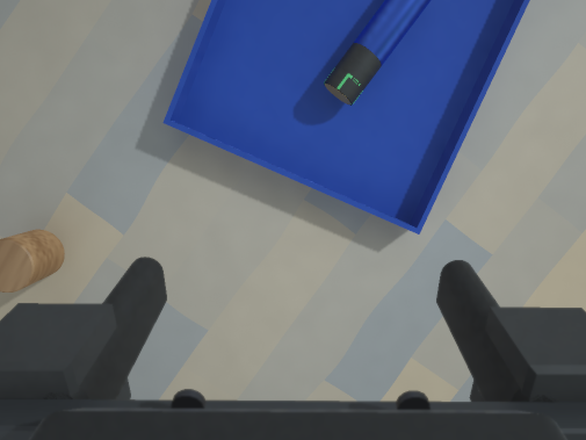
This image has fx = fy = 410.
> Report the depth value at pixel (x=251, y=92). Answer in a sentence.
Its depth is about 214 mm.
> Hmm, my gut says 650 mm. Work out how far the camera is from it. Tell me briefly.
Looks like 214 mm.
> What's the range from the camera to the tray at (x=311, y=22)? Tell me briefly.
Depth: 209 mm.
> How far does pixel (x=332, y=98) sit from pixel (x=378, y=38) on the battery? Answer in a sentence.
That's roughly 37 mm.
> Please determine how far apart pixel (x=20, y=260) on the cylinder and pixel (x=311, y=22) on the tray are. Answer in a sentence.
I'd say 183 mm.
